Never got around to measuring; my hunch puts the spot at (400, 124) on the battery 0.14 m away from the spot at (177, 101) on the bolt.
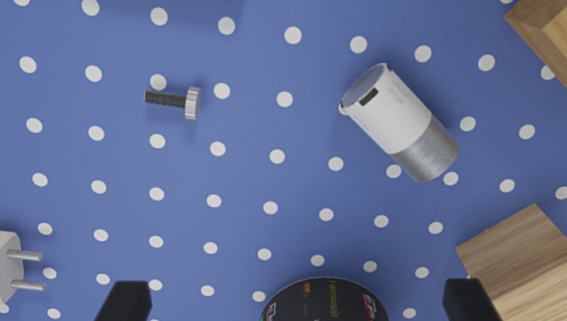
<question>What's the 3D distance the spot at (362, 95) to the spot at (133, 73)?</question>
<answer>Approximately 0.103 m.</answer>
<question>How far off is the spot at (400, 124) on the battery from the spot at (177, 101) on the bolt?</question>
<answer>approx 0.097 m</answer>
